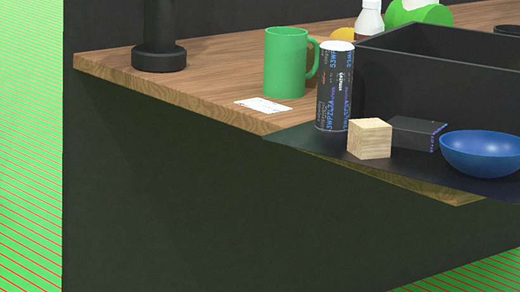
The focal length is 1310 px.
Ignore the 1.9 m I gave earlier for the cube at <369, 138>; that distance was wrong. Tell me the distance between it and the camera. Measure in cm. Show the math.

Real size ≈ 6.3 cm
Opposite edges: (348, 138), (391, 138)
Size in pixels = 391 − 348 = 43 px
Distance = focal length × real size / size in pixels = 1310 × 6.3 / 43 = 191.9 cm
